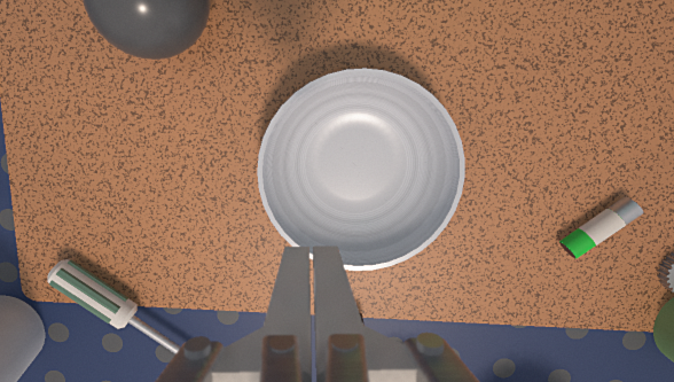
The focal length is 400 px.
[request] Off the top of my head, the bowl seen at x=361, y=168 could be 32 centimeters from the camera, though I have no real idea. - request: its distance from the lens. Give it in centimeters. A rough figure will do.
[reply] 27 centimeters.
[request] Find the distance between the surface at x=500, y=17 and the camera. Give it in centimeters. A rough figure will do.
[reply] 25 centimeters.
